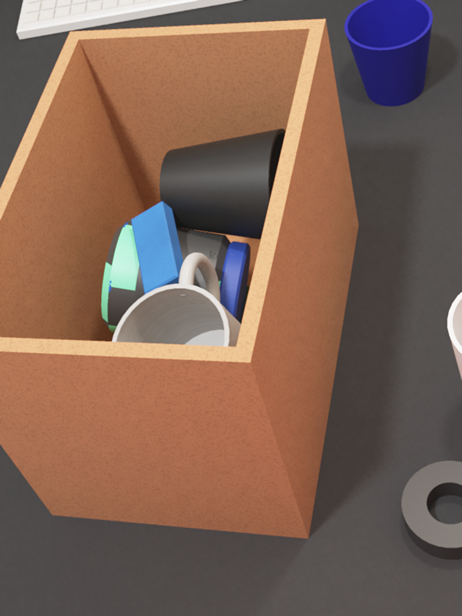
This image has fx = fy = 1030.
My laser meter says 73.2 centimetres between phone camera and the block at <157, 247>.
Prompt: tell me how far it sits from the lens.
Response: 73.2 centimetres

